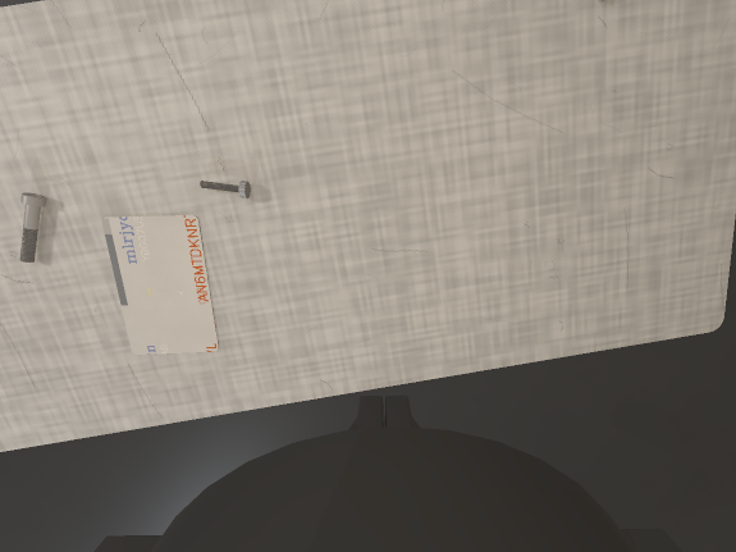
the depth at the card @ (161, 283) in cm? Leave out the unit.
20.5
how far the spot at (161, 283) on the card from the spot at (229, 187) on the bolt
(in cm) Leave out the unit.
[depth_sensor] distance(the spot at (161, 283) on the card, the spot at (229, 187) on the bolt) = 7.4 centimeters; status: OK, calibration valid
7.4
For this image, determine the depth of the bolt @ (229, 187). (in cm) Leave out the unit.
18.6
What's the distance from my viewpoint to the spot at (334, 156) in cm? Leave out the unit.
18.9
